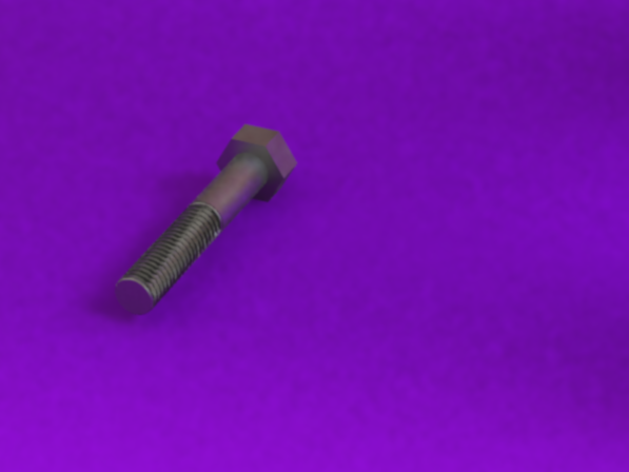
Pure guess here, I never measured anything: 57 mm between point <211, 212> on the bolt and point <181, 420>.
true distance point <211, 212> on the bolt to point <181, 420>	52 mm
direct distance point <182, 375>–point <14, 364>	30 mm
